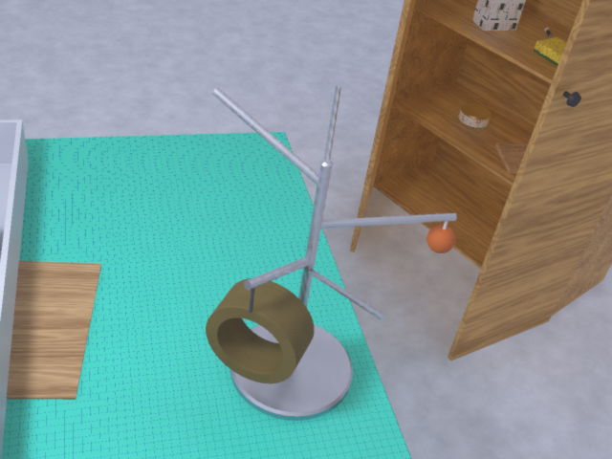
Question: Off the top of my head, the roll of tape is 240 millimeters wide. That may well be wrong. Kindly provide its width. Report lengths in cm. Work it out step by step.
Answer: Depth ≈ 73.6 cm
Endpoints: (218, 305), (302, 354)
Size in the image = √((302 - 218)² + (354 - 305)²) = 97 px
Focal length ≈ 730 px
Actual size = depth · size in the image / focal length = 73.6 · 97 / 730 = 9.8 cm
